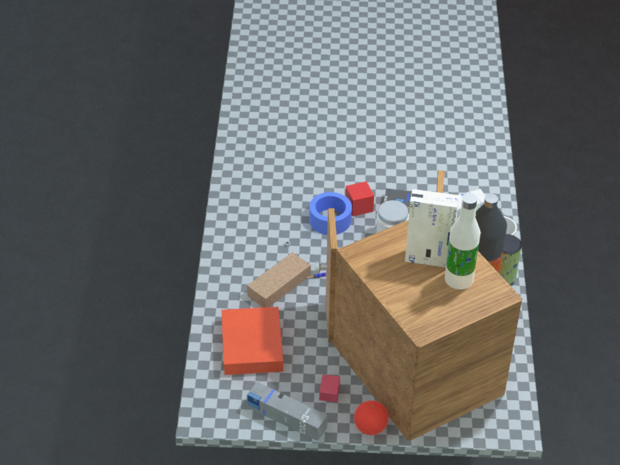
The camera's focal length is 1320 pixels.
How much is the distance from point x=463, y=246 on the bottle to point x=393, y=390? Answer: About 38 centimeters.
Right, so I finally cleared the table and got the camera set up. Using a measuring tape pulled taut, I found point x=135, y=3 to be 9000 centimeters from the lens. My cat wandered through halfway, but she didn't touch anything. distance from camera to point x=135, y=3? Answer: I think there's been a mix-up: it looks like 511 centimeters, not 9000 centimeters.
